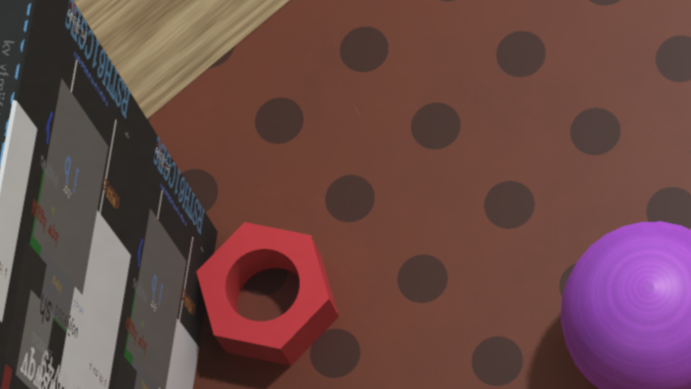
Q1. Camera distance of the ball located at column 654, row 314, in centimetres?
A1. 82

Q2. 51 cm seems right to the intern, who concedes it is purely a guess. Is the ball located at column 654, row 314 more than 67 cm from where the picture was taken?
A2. Yes.

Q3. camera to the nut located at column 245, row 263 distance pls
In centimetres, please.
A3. 89

